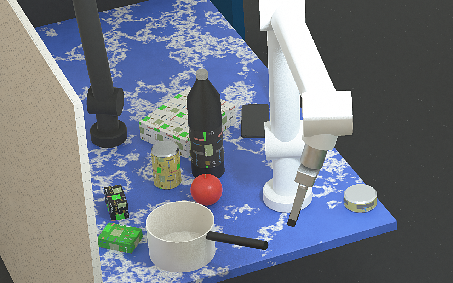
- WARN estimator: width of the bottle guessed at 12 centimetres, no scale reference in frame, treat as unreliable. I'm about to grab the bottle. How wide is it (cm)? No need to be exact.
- ~9 centimetres.
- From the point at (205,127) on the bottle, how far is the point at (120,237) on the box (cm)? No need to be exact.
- ~38 centimetres.
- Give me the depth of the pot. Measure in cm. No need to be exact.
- ~426 centimetres.
